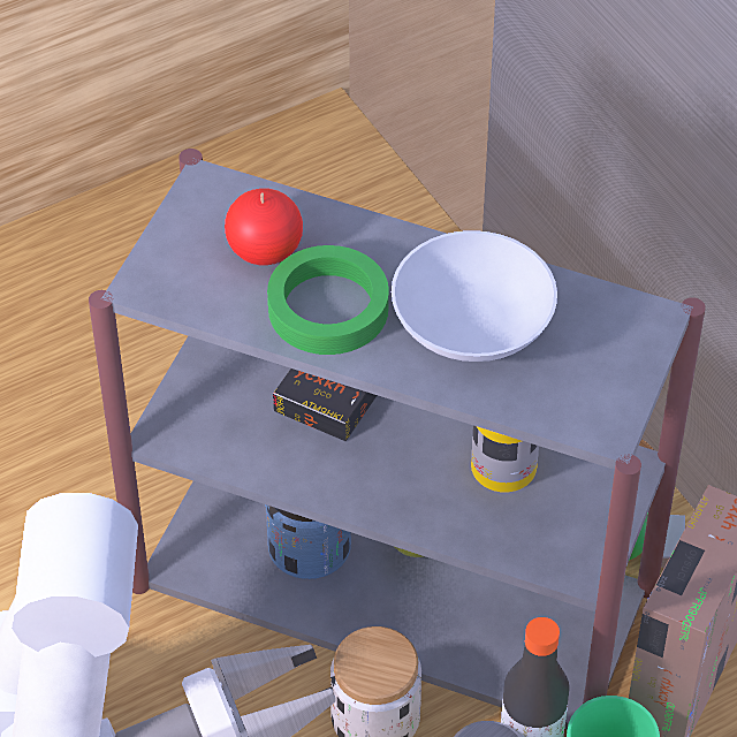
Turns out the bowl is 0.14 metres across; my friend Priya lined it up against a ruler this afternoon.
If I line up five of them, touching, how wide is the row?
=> That would be 0.7 metres.
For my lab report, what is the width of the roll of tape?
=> 0.1 metres
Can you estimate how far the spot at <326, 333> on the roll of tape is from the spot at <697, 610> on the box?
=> I get 0.43 metres.
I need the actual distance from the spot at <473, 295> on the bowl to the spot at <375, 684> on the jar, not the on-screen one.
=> It comes to 0.4 metres.
